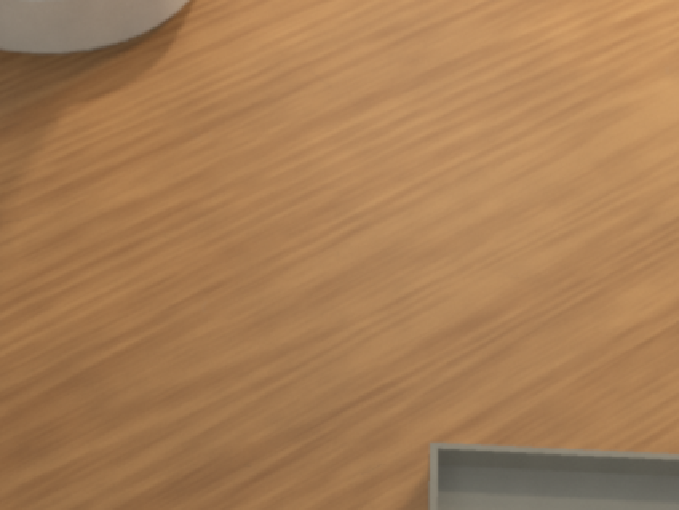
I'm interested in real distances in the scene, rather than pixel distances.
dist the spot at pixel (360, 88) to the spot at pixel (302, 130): 3.6 cm.
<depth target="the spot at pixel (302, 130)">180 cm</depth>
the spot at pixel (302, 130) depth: 180 cm.
